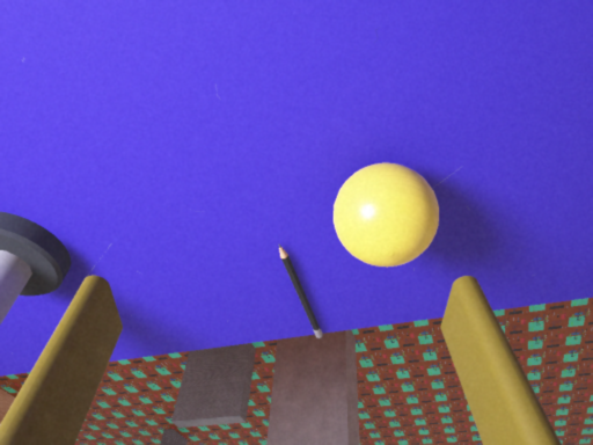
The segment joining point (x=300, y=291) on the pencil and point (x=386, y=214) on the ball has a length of 0.161 metres.
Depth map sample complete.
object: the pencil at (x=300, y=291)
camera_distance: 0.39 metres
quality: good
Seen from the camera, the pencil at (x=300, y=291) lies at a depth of 0.39 metres.
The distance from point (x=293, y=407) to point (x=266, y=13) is 1.817 metres.
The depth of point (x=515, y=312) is 1.961 metres.
